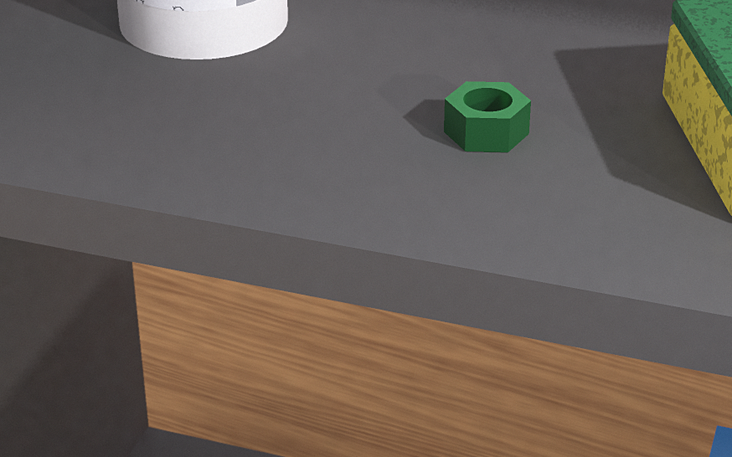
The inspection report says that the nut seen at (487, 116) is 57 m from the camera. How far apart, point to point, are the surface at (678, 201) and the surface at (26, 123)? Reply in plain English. approx 0.171 m
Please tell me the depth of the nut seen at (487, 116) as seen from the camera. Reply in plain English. I think there's been a mix-up: it looks like 0.418 m, not 57 m.
